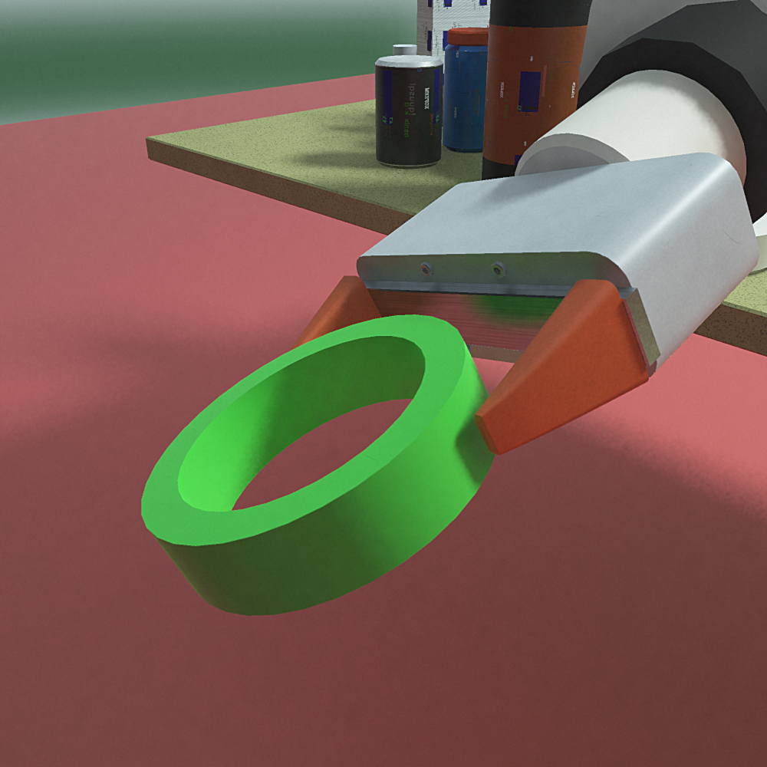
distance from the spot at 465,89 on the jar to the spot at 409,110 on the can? 10.1 centimeters.
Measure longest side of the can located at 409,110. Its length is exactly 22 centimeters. 22 centimeters.
